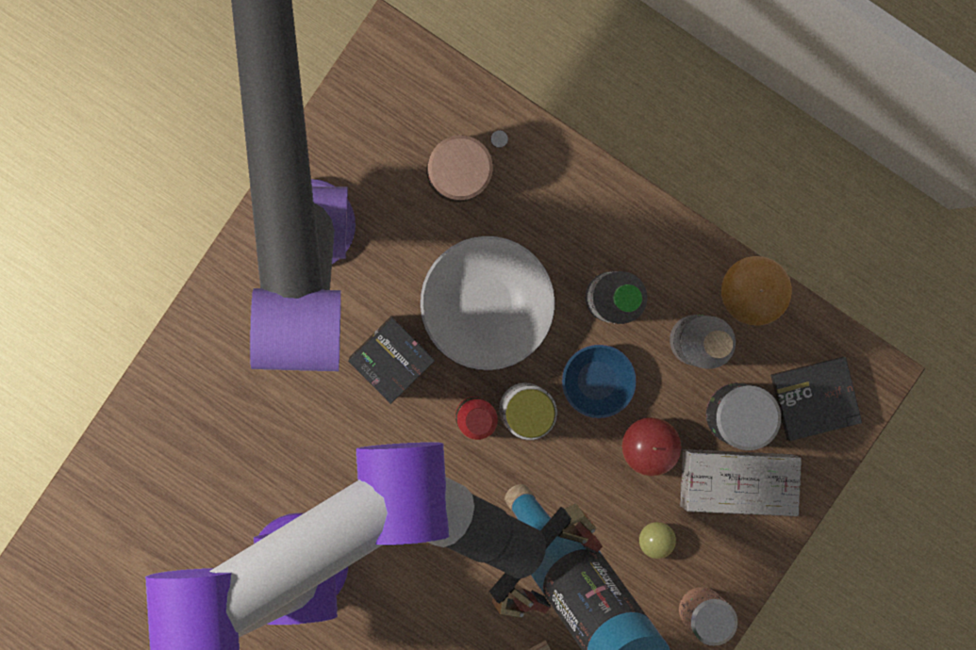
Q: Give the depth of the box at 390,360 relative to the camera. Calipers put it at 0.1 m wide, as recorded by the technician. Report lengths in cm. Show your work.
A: True size = 10.0 cm (from the question)
Edges: (368, 382), (412, 338)
Size in pixels = √((412 − 368)² + (382 − 338)²) = 62 px
Focal length ≈ 2810 px
Distance = focal length × true size / size in pixels = 2810 × 10.0 / 62 = 453.2 cm
